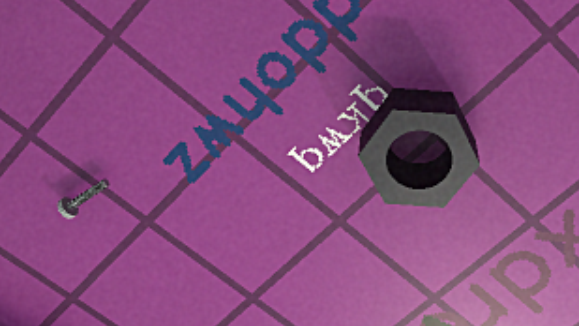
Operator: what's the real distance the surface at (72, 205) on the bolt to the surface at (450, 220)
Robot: 12.6 cm
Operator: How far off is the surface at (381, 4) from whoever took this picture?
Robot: 23.4 cm
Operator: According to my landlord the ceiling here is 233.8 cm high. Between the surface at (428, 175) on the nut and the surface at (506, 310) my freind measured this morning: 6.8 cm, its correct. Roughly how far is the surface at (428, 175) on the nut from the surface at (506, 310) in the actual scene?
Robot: 6.8 cm
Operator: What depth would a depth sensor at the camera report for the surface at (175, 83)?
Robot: 25.3 cm
